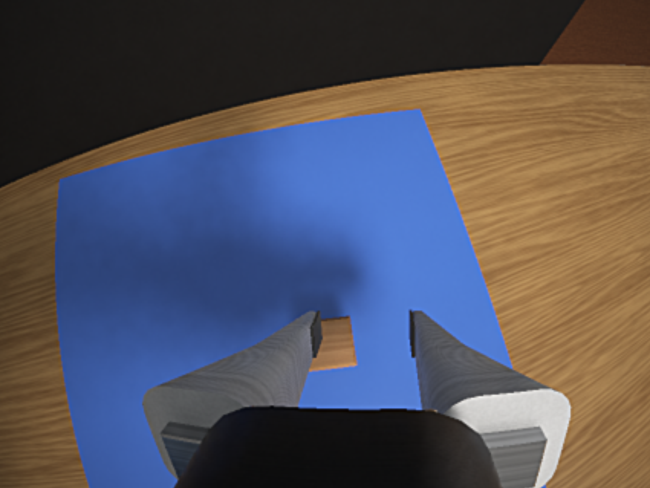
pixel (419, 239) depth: 22.6 cm
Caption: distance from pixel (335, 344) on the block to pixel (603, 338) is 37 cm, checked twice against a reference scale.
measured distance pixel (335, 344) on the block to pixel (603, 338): 37 cm
